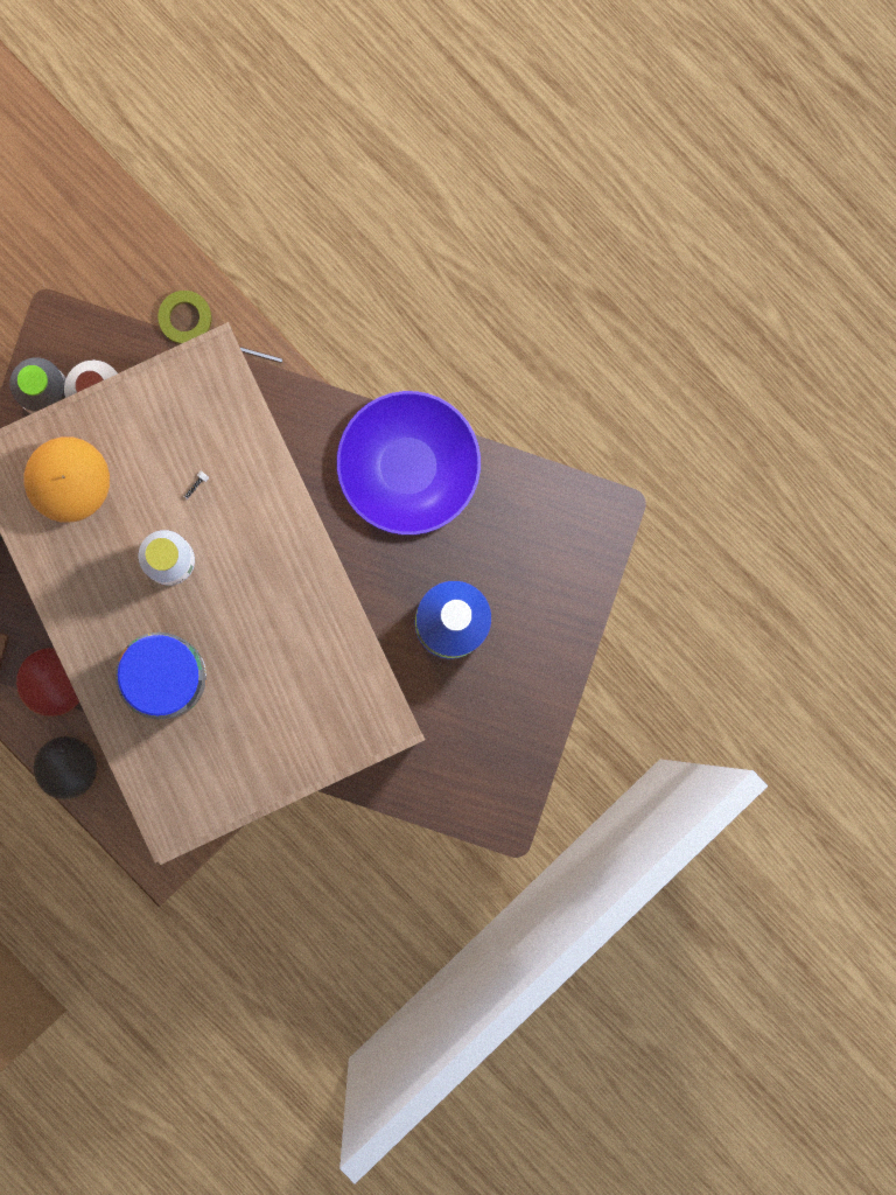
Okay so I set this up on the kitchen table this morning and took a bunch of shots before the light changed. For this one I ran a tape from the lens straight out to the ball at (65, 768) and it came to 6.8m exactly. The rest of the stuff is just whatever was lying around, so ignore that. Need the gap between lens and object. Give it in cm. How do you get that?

Distance from the camera ≈ 680.0 cm (as stated)
Answer: 680.0 cm
